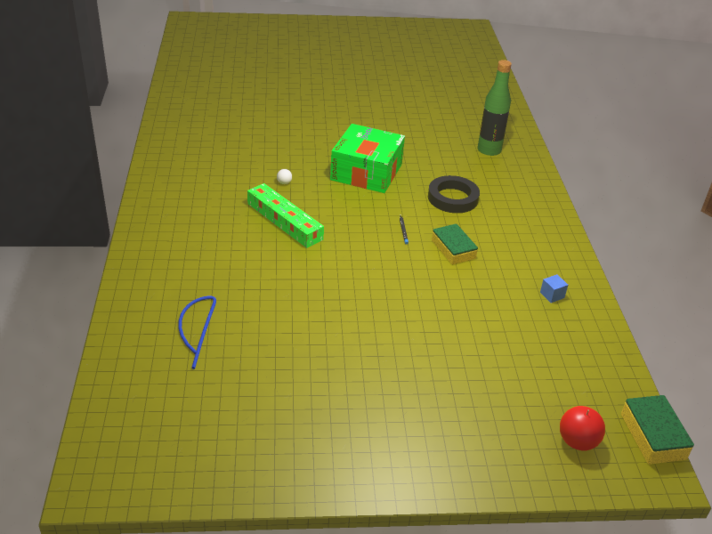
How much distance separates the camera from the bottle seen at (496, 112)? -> 2.01 metres
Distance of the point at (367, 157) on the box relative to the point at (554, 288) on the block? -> 0.52 metres
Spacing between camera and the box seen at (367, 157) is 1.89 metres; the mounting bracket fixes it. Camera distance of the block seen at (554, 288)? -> 1.65 metres
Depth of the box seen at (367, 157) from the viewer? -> 1.89 metres
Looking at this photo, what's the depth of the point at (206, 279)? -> 1.66 metres
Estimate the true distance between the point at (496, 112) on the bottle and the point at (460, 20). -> 0.81 metres
